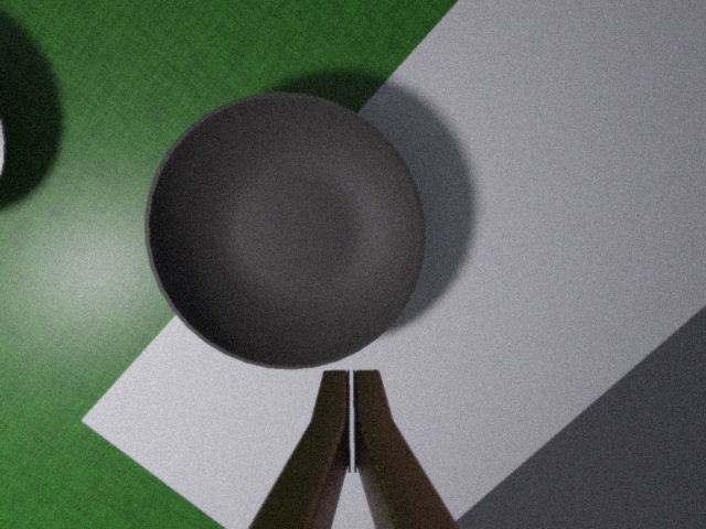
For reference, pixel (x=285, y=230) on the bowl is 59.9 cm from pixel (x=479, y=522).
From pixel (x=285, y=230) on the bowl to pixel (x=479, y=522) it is 59.9 cm.
